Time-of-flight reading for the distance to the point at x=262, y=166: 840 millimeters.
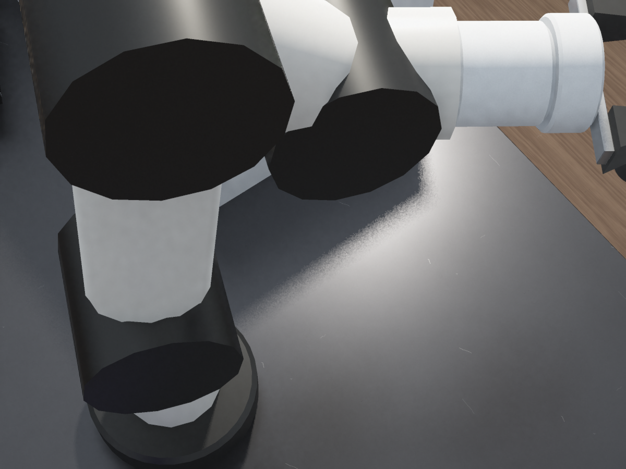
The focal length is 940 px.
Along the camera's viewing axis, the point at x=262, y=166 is 840 millimeters out.
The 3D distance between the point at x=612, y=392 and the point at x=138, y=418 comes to 378 millimeters.
